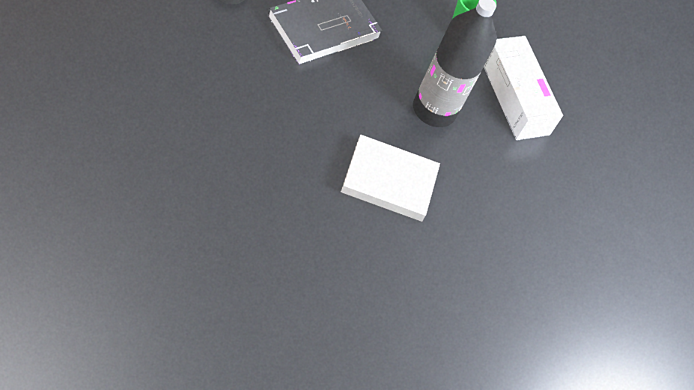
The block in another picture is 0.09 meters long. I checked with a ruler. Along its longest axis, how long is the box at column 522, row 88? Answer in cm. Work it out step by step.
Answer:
Depth ≈ 214.5 cm
Opposite edges: (500, 39), (542, 135)
Apparent size = √((542 − 500)² + (135 − 39)²) = 105 px
Focal length ≈ 1120 px
Real size = depth × apparent size ÷ focal length = 214.5 × 105 ÷ 1120 = 20.1 cm
